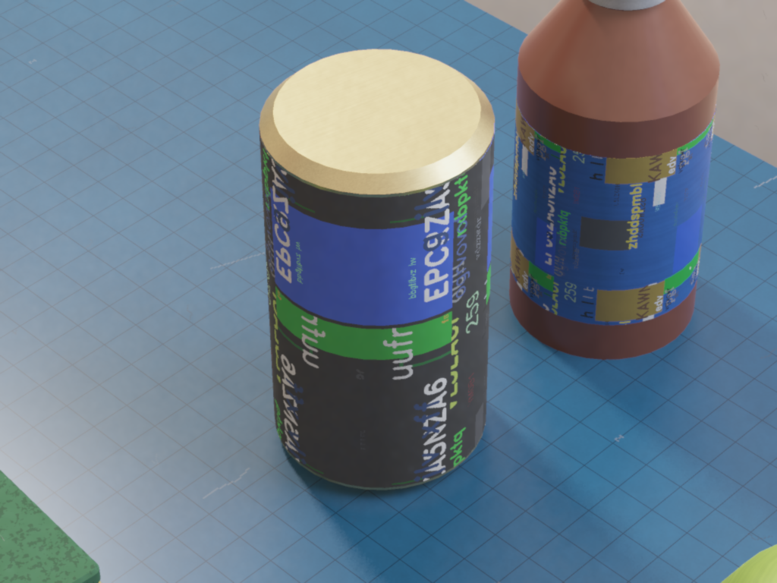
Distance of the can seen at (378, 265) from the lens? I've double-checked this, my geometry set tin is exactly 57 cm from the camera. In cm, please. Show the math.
Real size ≈ 6.5 cm
Opposite edges: (266, 269), (490, 269)
Size in pixels = 490 − 266 = 224 px
Focal length ≈ 2310 px
Distance = focal length × real size / size in pixels = 2310 × 6.5 / 224 = 67.0 cm
